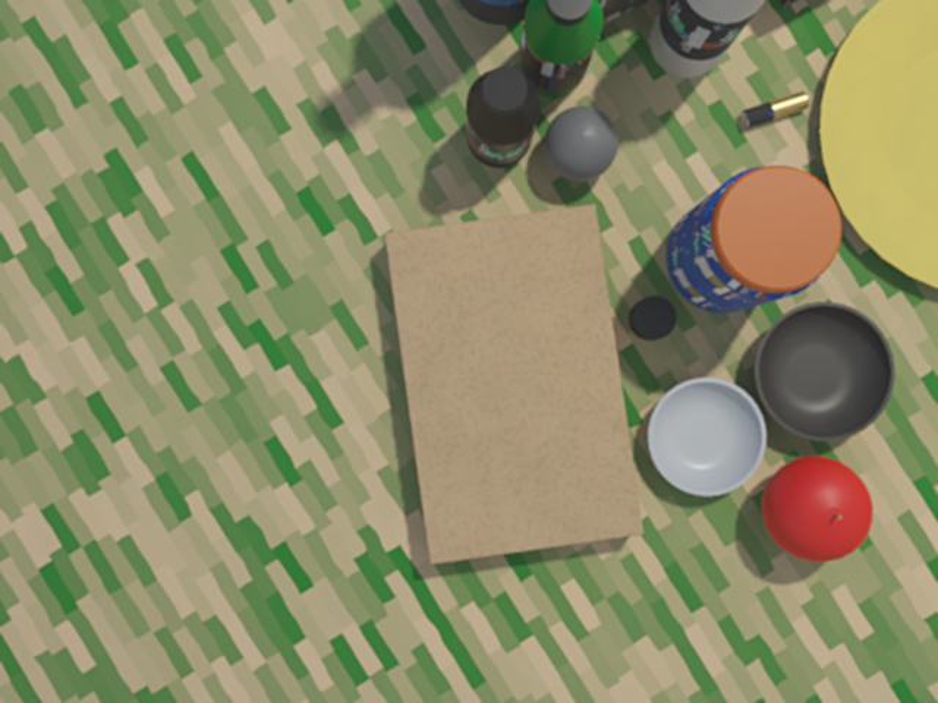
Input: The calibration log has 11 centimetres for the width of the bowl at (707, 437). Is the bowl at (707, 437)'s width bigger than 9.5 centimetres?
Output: Yes.
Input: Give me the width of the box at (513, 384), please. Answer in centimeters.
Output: 19.7 centimetres wide.
